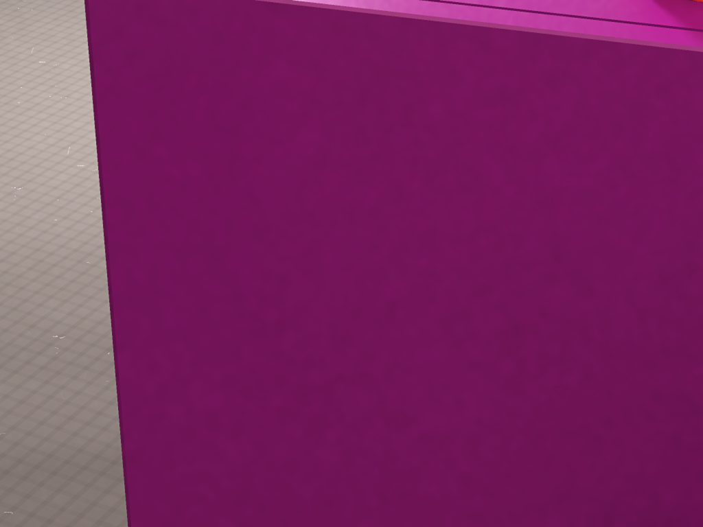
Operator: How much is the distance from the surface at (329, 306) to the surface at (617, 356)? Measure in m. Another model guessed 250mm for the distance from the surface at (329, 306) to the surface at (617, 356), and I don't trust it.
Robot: 0.097 metres
